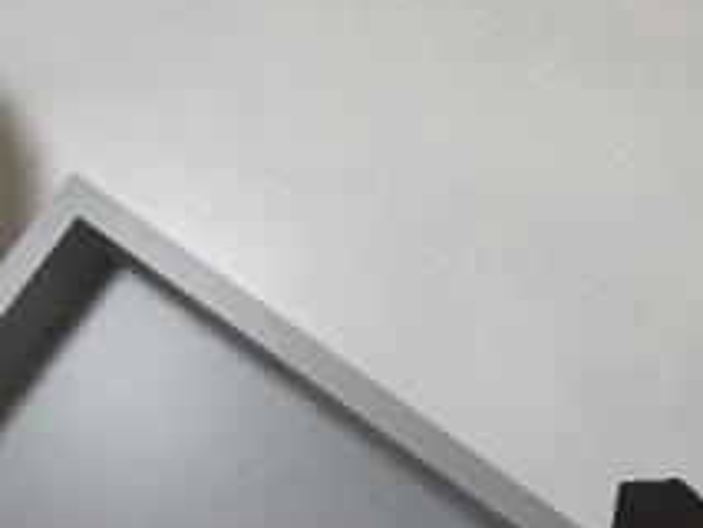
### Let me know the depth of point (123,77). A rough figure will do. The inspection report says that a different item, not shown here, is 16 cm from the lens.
Roughly 20 cm

